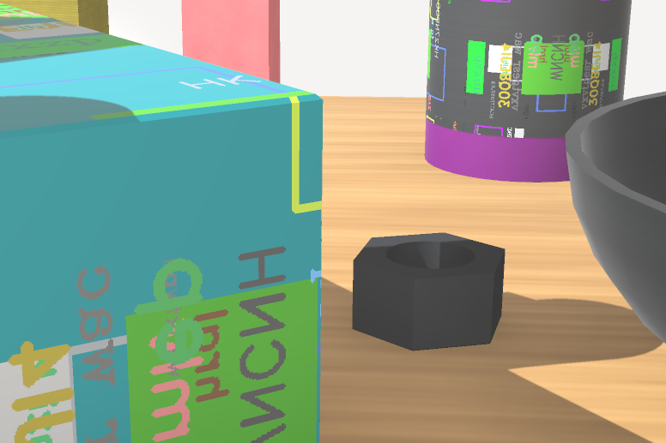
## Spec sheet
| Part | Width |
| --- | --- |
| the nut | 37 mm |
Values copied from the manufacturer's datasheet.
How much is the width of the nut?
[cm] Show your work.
Actual size ≈ 3.7 cm (from the question)
There's nothing to calculate: the width is 3.7 cm.
